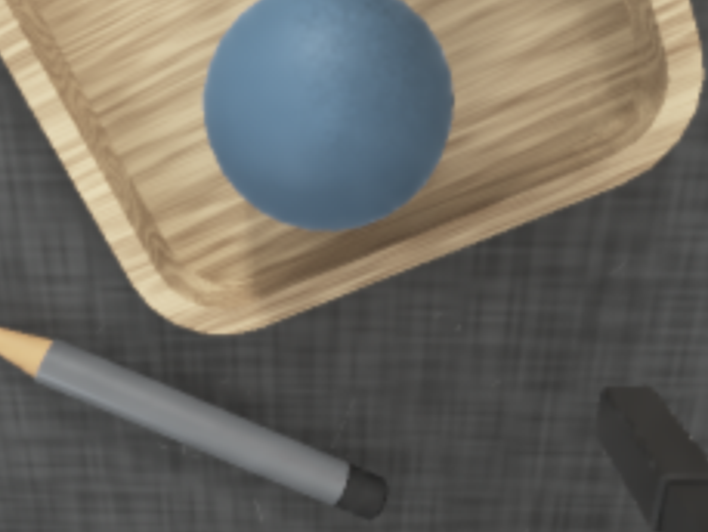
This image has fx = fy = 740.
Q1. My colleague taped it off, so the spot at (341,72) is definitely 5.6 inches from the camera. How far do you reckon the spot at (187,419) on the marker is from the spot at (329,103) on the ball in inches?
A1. 4.8

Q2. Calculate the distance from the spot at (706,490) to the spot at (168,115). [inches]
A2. 6.1

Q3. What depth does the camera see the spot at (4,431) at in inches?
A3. 9.3

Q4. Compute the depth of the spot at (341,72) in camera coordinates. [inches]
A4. 5.6

